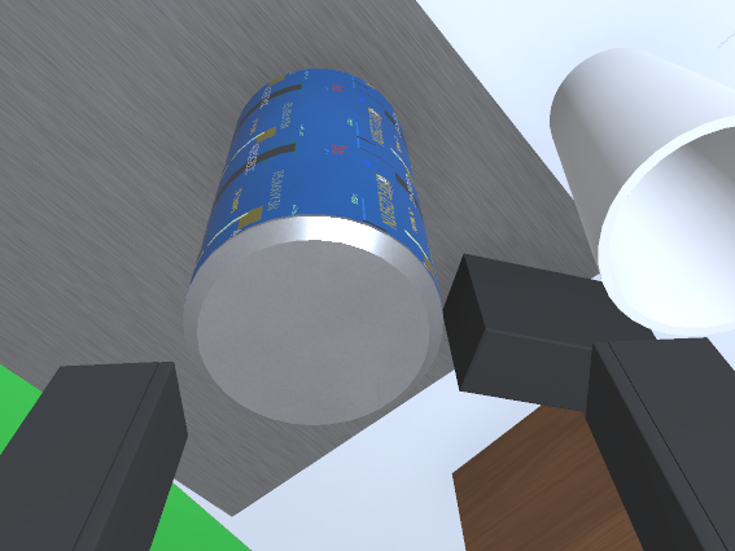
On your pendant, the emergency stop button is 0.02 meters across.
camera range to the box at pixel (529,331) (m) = 0.277
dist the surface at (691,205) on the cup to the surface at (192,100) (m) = 0.184
